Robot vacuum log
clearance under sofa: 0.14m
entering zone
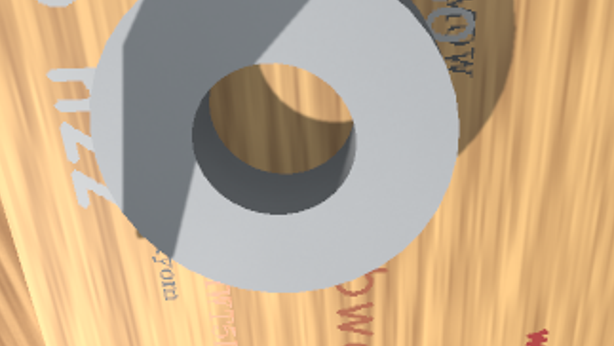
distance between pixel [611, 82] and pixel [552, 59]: 0.014m
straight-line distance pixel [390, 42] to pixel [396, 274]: 0.066m
